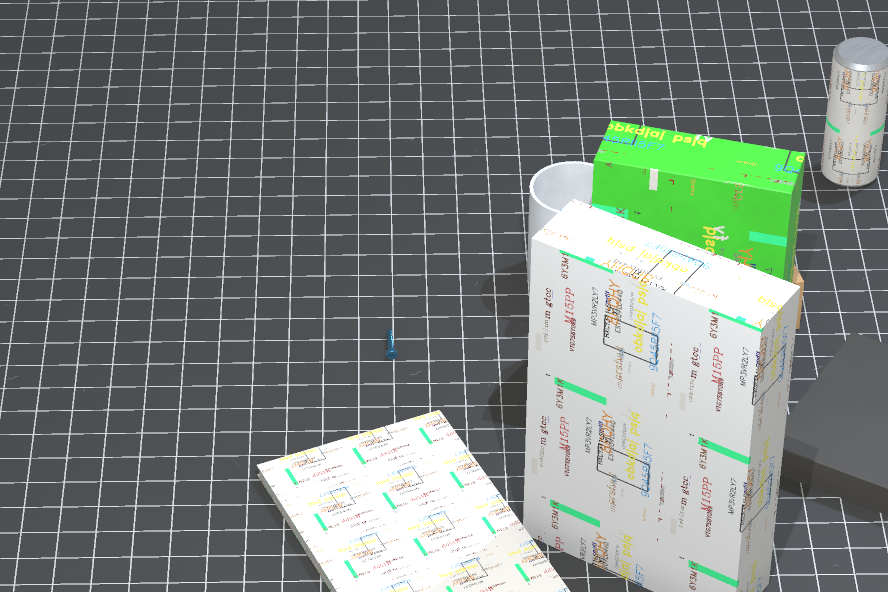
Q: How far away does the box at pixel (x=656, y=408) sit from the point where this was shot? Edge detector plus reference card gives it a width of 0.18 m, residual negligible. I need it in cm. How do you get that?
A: Physical span ≈ 18.0 cm (given)
Endpoints: (527, 399), (784, 426)
Span in the image = sqrt((784 - 527)^2 + (426 - 399)^2) = 258 px
Focal length ≈ 2920 px
Depth = focal length * physical span / span in the image = 2920 * 18.0 / 258 = 203.7 cm
